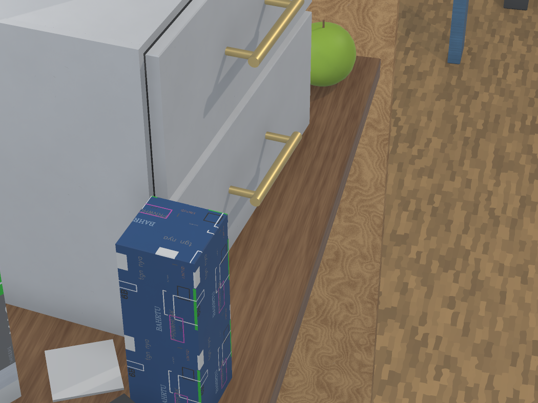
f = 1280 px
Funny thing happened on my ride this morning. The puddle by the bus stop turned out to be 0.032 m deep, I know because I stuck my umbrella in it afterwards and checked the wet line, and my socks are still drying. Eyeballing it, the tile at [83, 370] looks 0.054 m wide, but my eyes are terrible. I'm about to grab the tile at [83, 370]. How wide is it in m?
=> About 0.064 m.
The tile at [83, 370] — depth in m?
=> About 1.181 m.
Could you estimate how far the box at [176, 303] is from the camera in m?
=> About 1.039 m.
